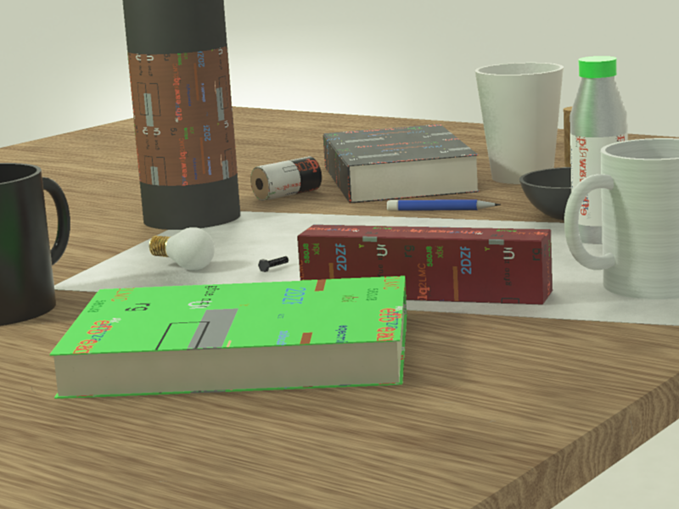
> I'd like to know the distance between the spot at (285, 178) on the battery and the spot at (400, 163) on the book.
approximately 11.1 cm
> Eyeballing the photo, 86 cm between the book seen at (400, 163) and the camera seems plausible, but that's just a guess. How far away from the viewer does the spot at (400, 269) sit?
approximately 111.4 cm
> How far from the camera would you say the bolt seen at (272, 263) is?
approximately 122.3 cm
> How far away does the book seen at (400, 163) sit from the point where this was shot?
approximately 144.3 cm
